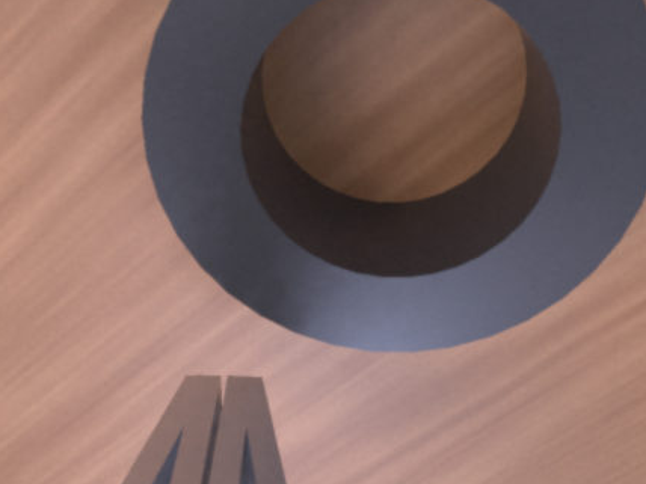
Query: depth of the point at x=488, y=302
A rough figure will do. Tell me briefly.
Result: The camera sees the point at x=488, y=302 at a depth of 9 cm.
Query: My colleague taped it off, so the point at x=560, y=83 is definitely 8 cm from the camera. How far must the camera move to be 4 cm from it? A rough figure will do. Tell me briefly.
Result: Going by the figure you gave, it's 4 cm.
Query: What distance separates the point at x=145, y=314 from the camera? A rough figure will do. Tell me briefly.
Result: The distance from the camera to the point at x=145, y=314 is 12 cm.
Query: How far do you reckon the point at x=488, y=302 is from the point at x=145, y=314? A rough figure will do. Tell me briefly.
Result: Taking depth into account, the point at x=488, y=302 and the point at x=145, y=314 are 5 cm apart.
